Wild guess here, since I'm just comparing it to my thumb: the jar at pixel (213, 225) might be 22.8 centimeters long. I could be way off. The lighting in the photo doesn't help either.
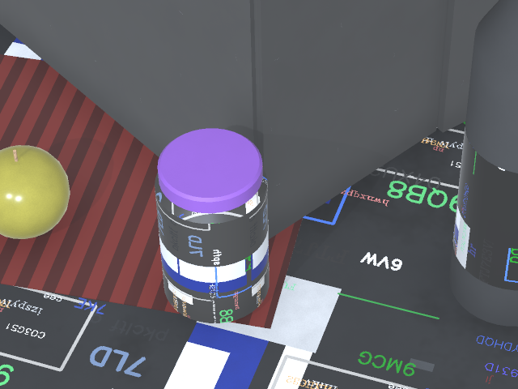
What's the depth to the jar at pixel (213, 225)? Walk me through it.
True size: about 14.4 cm
Opposite edges: (206, 129), (220, 323)
Size in pixels = sqrt((220 - 206)^2 + (323 - 129)^2) = 195 px
Focal length: about 1560 px
Depth = focal length * true size / size in pixels = 1560 * 14.4 / 195 = 115.2 cm
